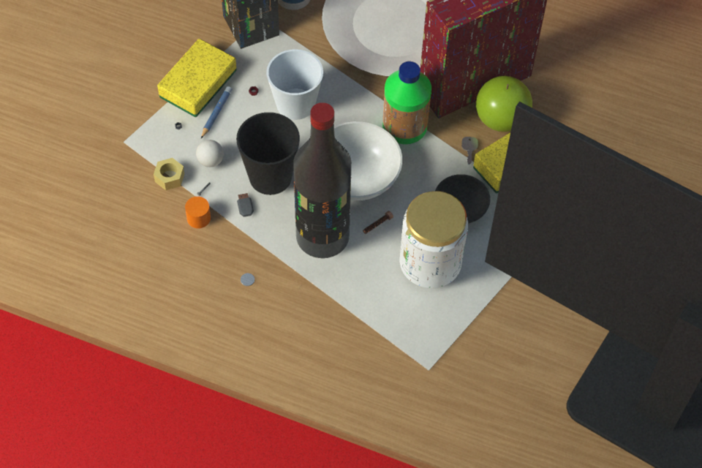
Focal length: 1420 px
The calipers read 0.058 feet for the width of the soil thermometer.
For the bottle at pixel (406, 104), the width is 0.2 feet.
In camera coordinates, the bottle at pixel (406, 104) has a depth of 6.6 feet.
